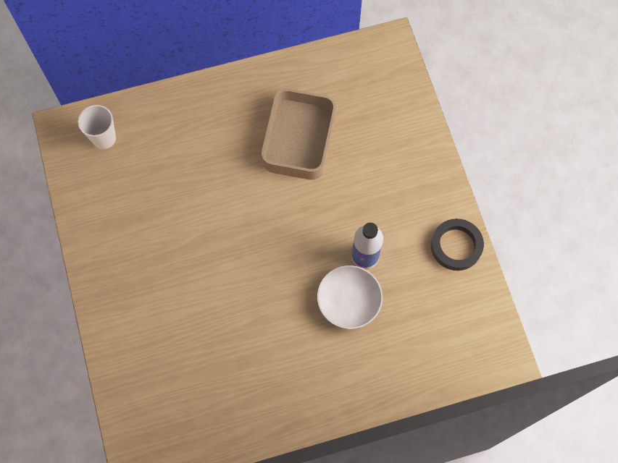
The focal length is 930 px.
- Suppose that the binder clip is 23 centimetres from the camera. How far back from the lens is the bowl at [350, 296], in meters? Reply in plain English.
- Approximately 1.97 m.
